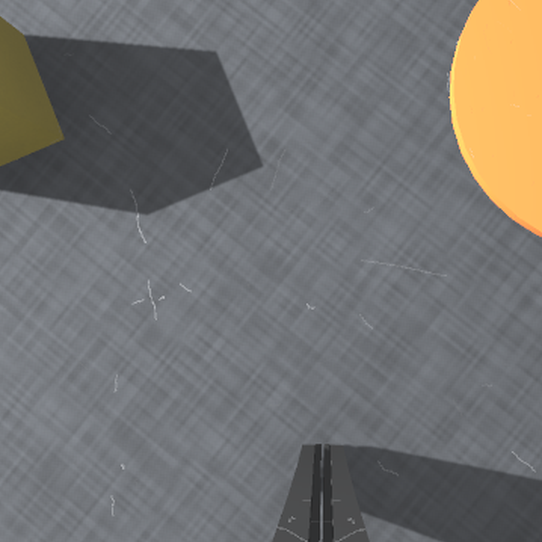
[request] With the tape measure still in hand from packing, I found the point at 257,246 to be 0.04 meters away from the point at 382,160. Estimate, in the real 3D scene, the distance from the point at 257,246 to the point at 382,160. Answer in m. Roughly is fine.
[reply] 0.04
